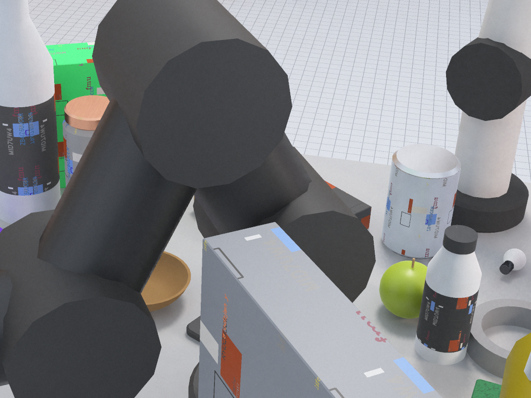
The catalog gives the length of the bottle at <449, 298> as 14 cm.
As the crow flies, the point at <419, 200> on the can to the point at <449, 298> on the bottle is 17.7 cm.
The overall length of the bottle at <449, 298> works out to 14 cm.
